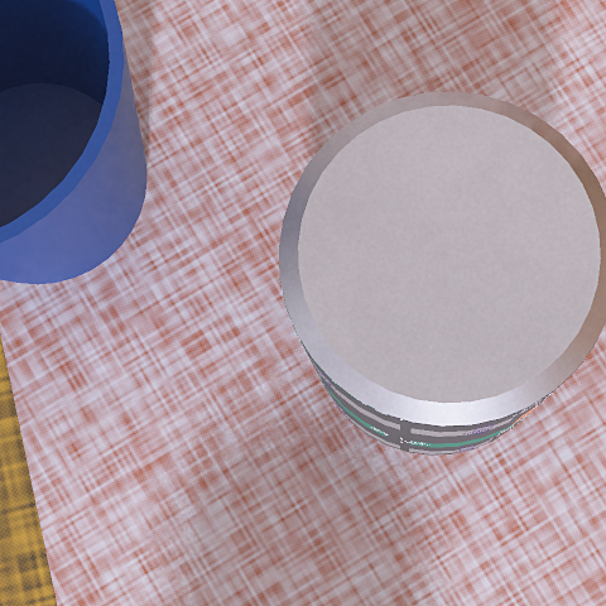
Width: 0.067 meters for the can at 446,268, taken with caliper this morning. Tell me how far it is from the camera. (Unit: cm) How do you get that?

Actual size = 6.7 cm (given)
Opposite edges: (318, 374), (573, 148)
Size in pixels = sqrt((573 - 318)**2 + (374 - 148)**2) = 341 px
Focal length ~ 1500 px
Depth = focal length * actual size / size in pixels = 1500 * 6.7 / 341 = 29.5 cm
